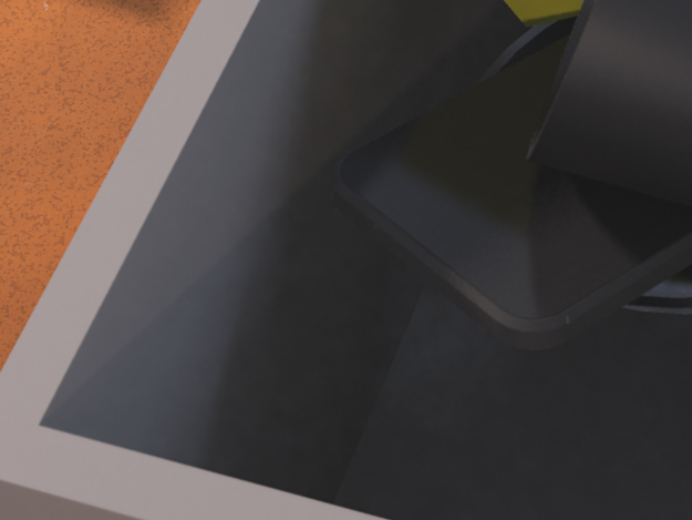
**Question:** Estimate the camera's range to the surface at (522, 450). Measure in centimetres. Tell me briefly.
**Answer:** Looks like 55.1 centimetres.

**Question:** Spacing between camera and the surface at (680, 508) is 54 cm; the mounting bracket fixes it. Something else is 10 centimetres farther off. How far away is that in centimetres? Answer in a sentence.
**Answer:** It works out to 64 centimetres.

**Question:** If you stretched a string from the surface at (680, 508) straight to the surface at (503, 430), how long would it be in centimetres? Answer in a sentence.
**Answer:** It comes to 5.2 centimetres.

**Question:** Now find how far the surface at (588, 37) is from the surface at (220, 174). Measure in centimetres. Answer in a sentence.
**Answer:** I get 8.8 centimetres.

